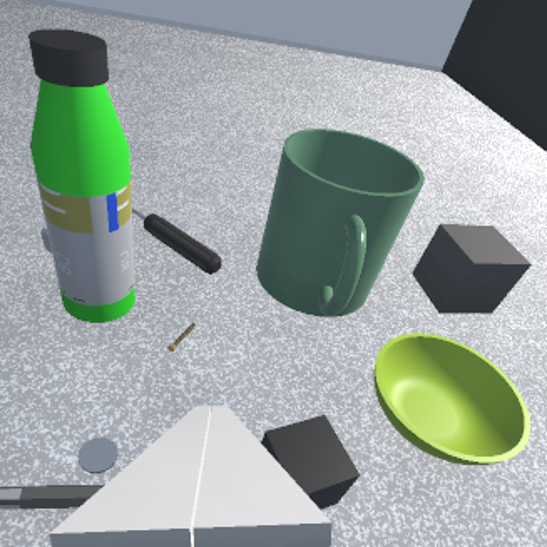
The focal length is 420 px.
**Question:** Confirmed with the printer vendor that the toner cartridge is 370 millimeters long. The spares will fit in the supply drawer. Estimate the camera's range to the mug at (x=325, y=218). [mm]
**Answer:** 254 millimeters

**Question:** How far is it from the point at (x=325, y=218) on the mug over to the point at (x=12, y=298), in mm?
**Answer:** 199 millimeters

